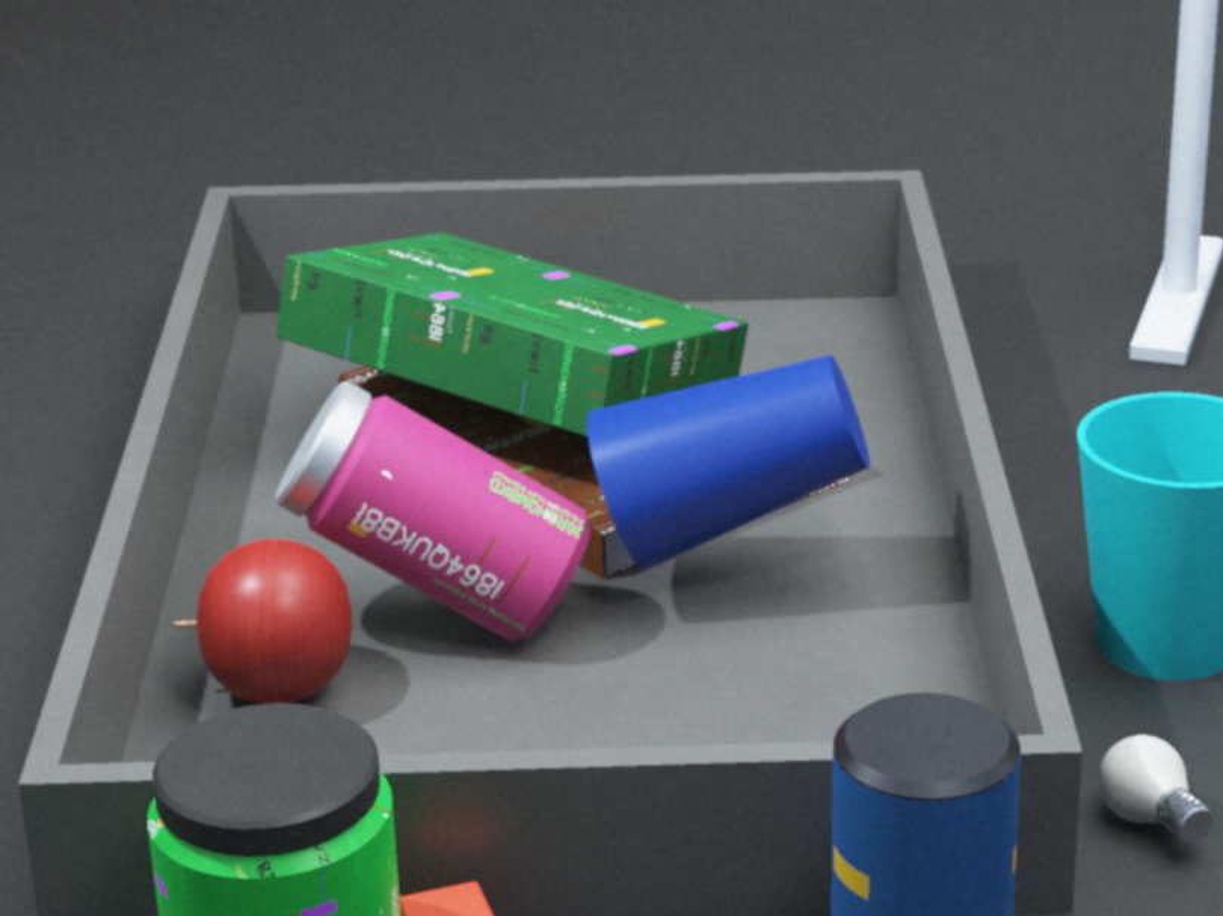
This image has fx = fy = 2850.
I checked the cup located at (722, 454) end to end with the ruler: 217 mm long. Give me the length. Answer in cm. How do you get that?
Actual size ≈ 21.7 cm, as given
So the length is 21.7 cm.
